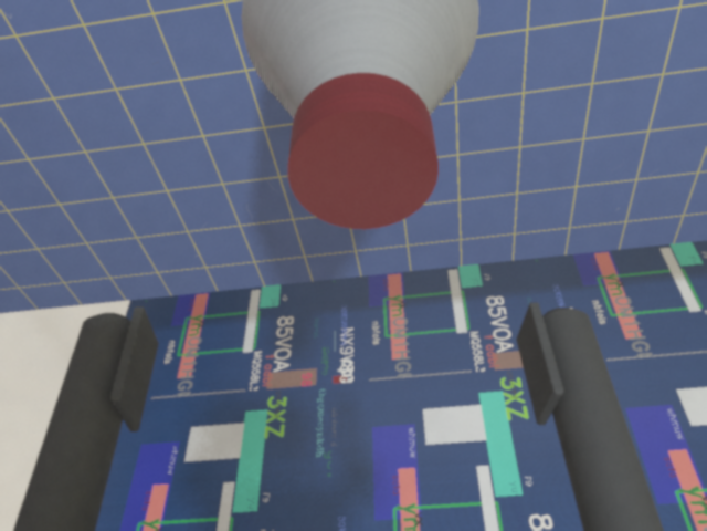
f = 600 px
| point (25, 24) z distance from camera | 0.298 m |
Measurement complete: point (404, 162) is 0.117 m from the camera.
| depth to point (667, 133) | 0.348 m |
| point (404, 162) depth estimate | 0.117 m |
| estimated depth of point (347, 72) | 0.122 m |
